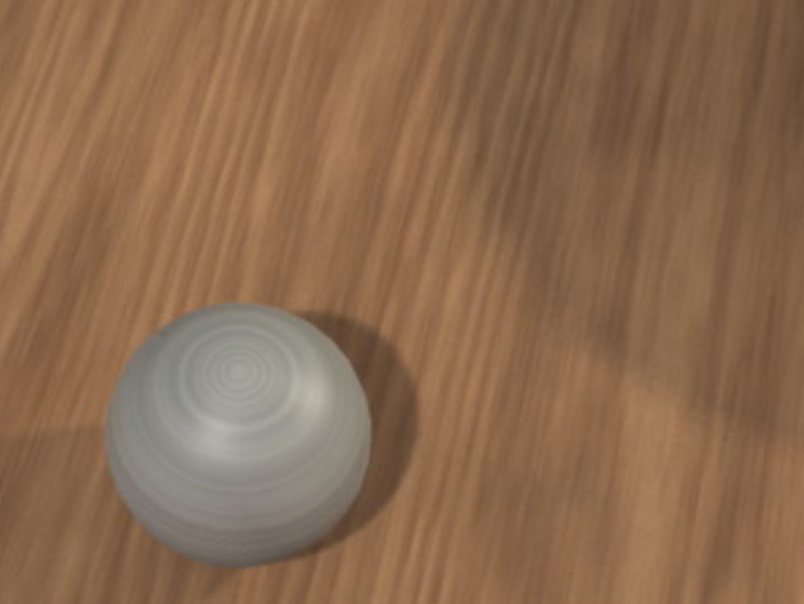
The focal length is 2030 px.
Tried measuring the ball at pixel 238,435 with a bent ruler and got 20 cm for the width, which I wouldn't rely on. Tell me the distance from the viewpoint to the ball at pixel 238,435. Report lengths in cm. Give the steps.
True span ≈ 3.8 cm
Edges: (145, 342), (331, 528)
Apparent span = sqrt((331 - 145)^2 + (528 - 342)^2) = 263 px
Depth = focal length * true span / apparent span = 2030 * 3.8 / 263 = 29.3 cm
